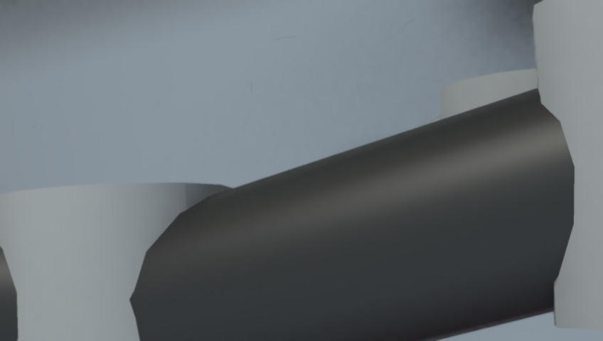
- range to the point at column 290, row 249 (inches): 17.6
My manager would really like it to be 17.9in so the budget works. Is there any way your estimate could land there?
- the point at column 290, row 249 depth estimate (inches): 17.6
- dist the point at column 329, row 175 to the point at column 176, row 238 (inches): 2.7
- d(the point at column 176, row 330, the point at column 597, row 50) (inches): 7.7
